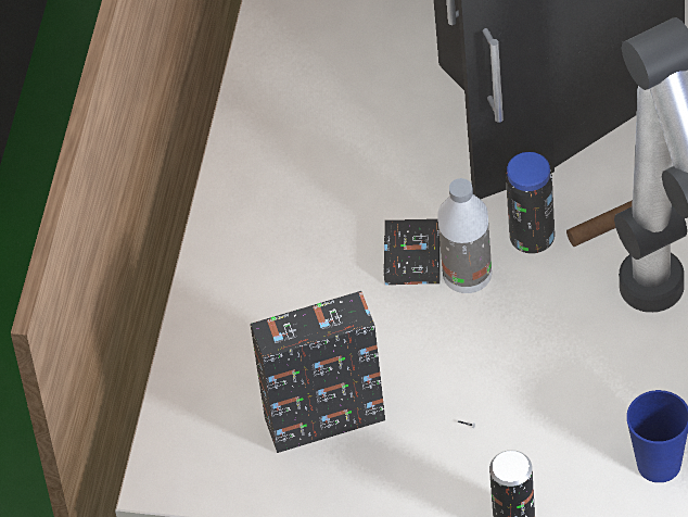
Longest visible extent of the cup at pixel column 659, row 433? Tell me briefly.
12cm.
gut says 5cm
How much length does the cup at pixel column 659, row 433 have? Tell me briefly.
Approximately 12cm.
